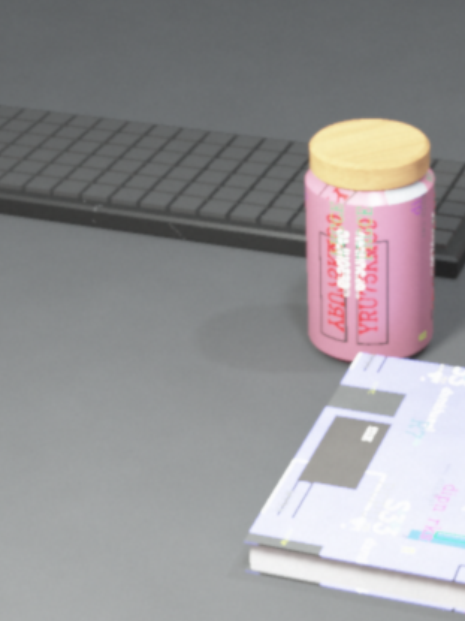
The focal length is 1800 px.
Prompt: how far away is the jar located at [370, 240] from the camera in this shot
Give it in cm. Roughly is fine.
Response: 88 cm.

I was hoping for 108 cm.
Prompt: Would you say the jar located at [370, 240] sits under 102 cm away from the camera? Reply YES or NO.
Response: YES.

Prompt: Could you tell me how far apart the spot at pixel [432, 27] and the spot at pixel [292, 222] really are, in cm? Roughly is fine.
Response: 39 cm.

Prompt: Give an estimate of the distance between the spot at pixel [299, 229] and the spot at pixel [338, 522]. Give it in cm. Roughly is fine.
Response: 29 cm.

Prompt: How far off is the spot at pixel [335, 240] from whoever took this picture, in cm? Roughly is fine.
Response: 89 cm.

